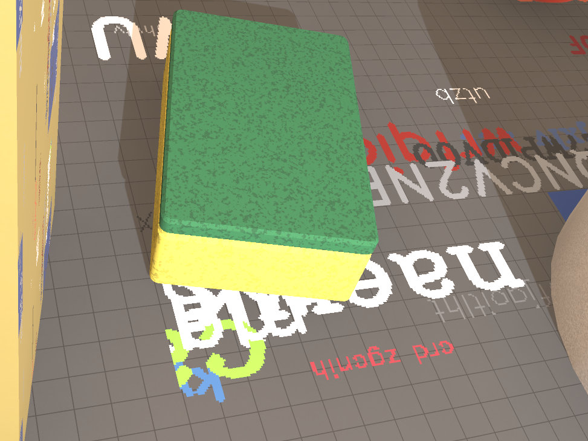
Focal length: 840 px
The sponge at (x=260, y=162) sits 0.25 metres from the camera.
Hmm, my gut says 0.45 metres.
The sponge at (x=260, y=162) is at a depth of 0.25 metres.
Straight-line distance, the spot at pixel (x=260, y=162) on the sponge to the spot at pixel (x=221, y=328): 0.05 metres.
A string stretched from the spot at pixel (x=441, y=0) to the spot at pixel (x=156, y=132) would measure 0.17 metres.
